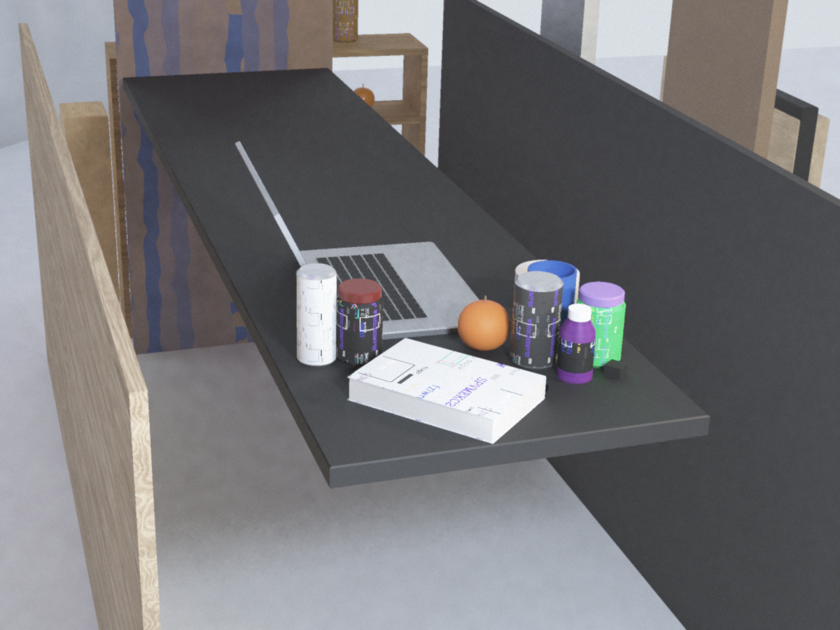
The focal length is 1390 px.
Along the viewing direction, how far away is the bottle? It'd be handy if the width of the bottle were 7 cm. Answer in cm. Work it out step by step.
Actual size ≈ 4.6 cm
Opposite edges: (559, 342), (594, 345)
Size in the image = √((594 - 559)² + (345 - 342)²) = 35 px
Depth = focal length × actual size / size in the image = 1390 × 4.6 / 35 = 182.7 cm
